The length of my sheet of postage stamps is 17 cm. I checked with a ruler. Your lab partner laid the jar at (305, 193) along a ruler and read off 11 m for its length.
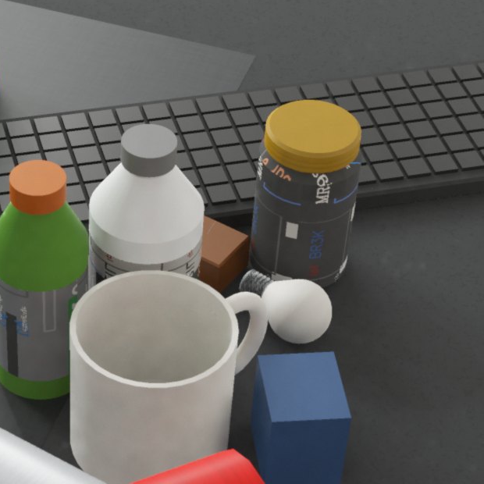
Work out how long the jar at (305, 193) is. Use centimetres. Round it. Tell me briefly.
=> I think there's been a mix-up: it looks like 11 cm, not 11 m.
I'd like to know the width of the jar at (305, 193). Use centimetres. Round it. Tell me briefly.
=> The jar at (305, 193): about 6 cm.
